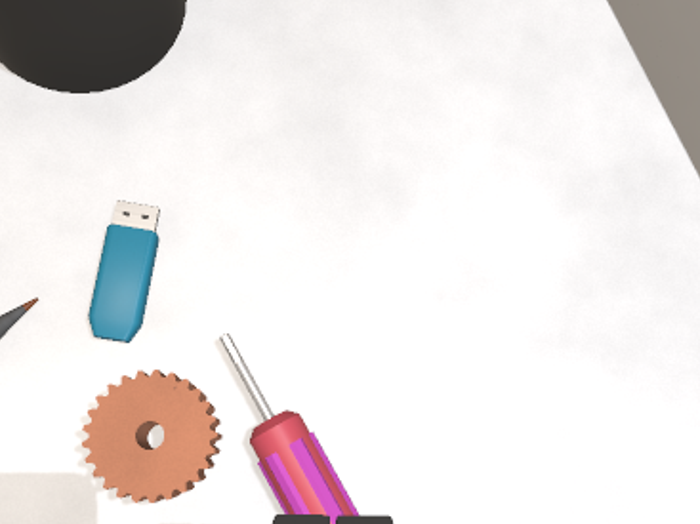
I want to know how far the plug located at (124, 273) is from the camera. Approximately 24.2 cm
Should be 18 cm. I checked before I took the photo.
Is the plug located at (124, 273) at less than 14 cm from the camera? No
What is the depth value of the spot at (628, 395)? Approximately 19.2 cm
